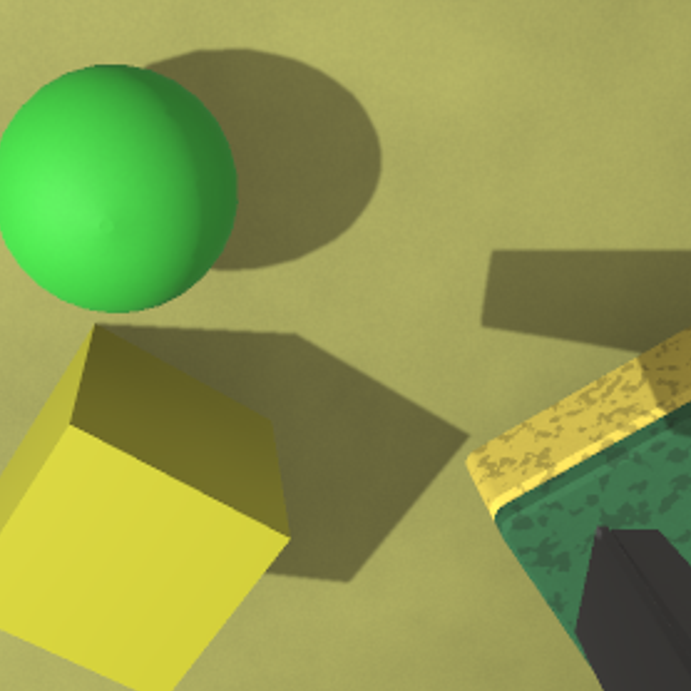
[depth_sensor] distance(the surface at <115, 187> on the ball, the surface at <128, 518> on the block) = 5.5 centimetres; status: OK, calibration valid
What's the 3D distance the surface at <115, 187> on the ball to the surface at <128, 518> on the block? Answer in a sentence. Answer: I get 5.5 centimetres.
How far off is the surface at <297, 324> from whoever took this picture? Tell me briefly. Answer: 19 centimetres.
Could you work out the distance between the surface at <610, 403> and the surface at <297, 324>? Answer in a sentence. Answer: It comes to 6.3 centimetres.
